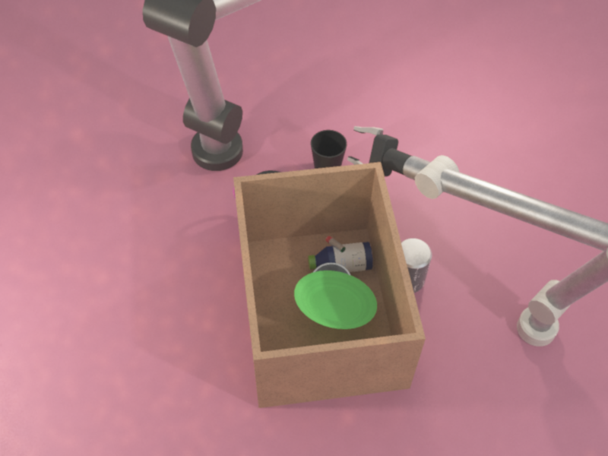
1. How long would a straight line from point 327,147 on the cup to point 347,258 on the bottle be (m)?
approx. 0.32 meters
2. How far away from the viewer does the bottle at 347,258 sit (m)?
approx. 1.6 meters
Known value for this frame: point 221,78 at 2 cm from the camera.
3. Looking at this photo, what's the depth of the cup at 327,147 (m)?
approx. 1.79 meters
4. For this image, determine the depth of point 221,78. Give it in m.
I think there's been a mix-up: it looks like 1.99 meters, not 2 cm.
